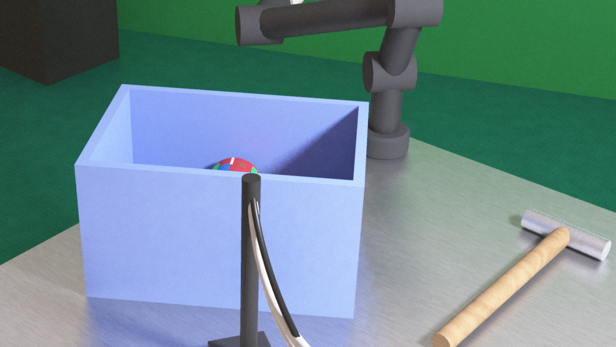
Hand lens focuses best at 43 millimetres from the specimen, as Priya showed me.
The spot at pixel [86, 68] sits 3729 millimetres from the camera.
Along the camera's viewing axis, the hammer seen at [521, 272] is 1110 millimetres out.
